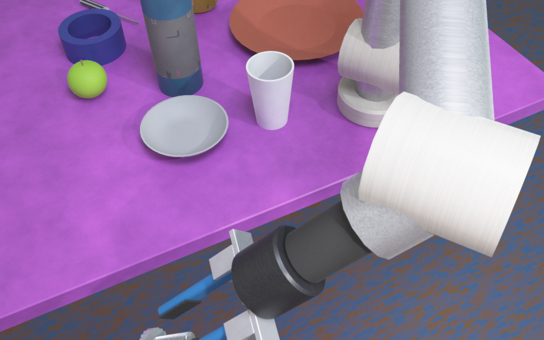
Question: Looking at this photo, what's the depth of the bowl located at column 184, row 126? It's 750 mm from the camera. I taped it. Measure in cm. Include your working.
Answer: Depth = 75.0 cm (your figure)
So the depth is 75.0 cm.
